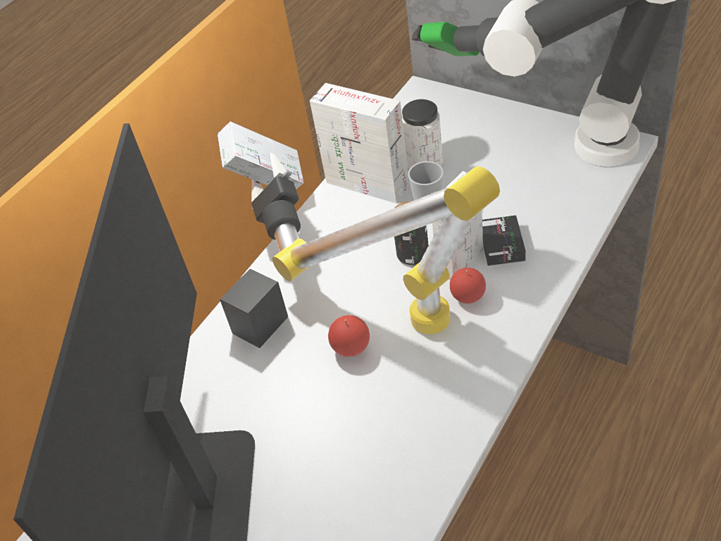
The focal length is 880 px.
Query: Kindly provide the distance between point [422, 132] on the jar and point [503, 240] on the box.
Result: approx. 10.8 inches
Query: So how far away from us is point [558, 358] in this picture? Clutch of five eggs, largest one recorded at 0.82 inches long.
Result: approx. 95.9 inches
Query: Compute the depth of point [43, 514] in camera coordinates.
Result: approx. 33.4 inches
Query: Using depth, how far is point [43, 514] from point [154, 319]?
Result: approx. 16.3 inches
